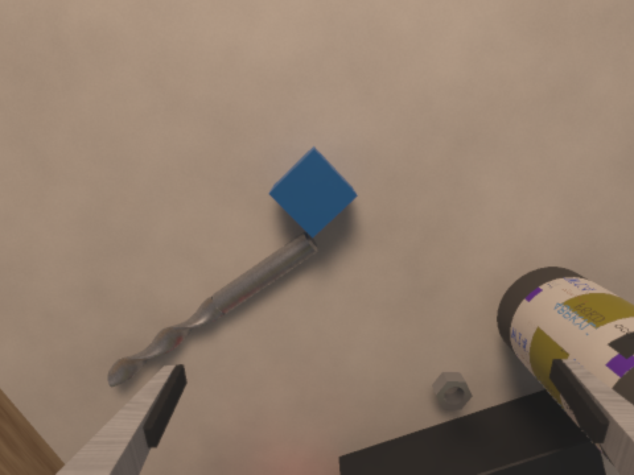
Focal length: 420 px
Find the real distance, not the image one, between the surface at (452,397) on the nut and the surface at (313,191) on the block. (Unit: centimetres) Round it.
13 cm.
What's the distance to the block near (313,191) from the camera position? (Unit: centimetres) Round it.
17 cm.
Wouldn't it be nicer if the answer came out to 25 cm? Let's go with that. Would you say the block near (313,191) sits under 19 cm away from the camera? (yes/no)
Yes.
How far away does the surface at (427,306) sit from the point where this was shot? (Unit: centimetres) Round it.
21 cm.
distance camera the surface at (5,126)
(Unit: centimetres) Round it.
18 cm.
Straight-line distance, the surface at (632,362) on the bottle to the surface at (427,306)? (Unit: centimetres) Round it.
9 cm.
